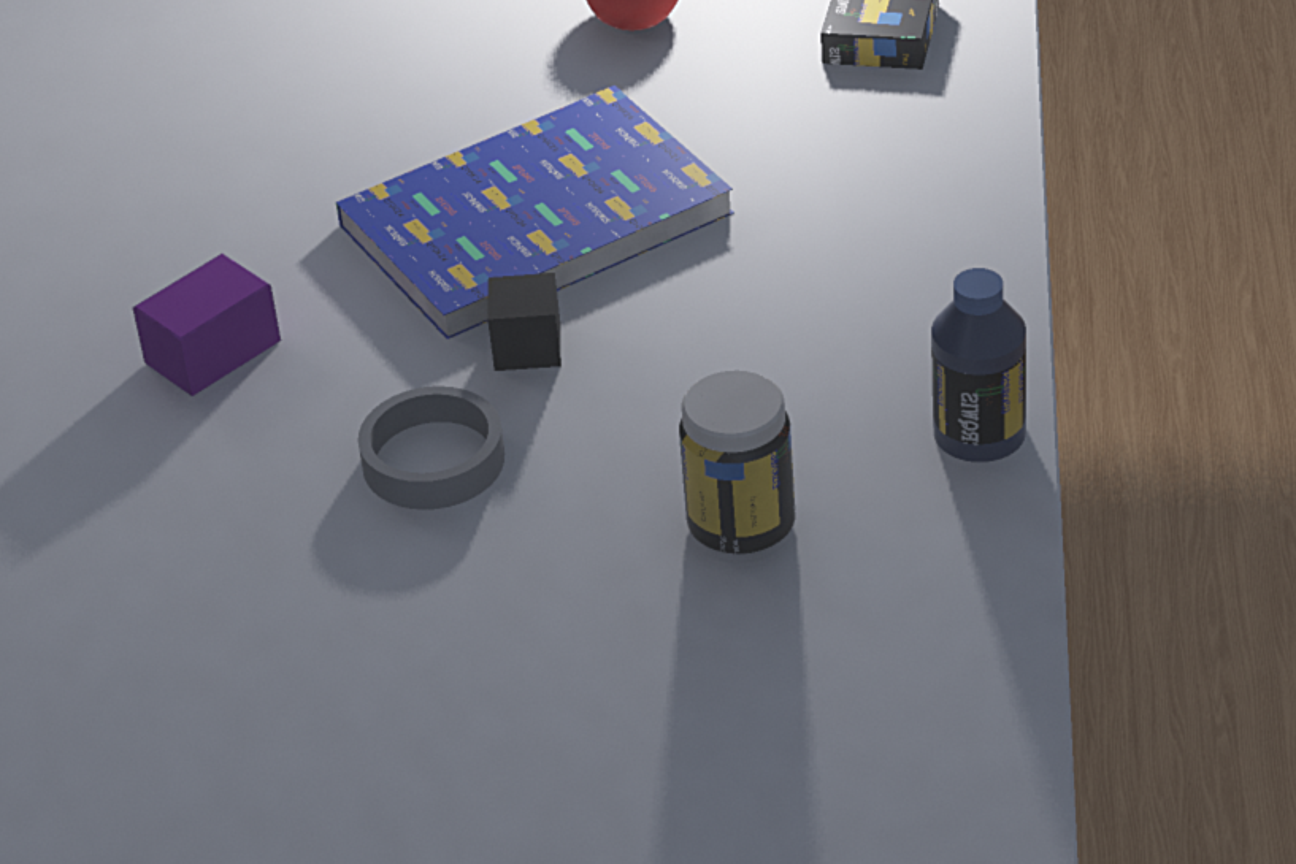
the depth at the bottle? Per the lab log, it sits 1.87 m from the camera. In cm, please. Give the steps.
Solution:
Depth = 187.0 cm (given)
There's nothing to calculate: the depth is 187.0 cm.
